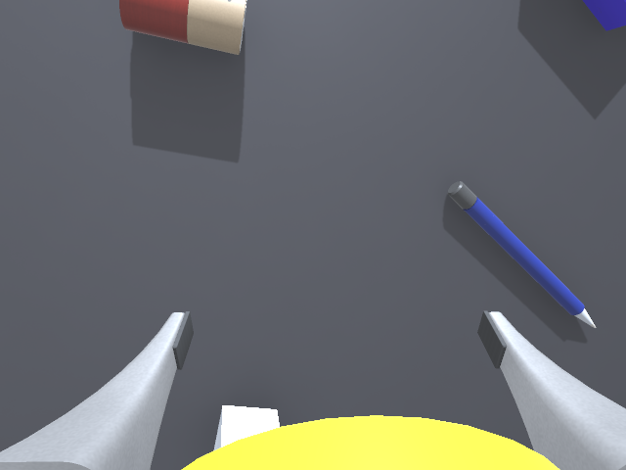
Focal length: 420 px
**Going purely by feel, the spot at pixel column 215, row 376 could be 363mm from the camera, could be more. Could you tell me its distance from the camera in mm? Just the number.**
238

